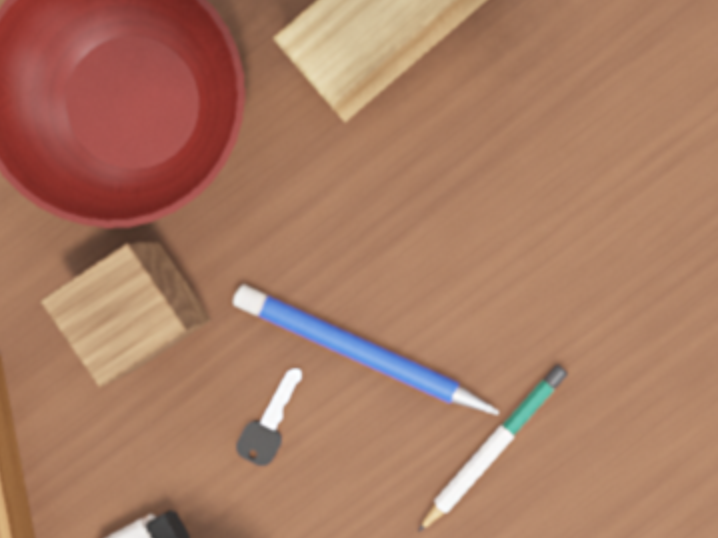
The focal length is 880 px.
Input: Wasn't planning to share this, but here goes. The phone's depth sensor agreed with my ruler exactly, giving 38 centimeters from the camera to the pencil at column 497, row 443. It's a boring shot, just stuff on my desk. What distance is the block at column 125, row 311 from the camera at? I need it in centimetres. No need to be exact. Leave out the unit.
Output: 36
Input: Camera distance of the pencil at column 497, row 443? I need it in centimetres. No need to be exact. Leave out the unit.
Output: 38
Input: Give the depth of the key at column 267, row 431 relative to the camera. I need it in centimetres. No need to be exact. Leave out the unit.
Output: 39
